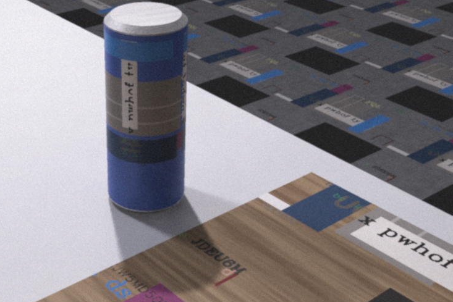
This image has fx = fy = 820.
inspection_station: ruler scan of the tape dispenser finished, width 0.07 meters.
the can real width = 0.05 meters
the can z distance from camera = 0.51 meters
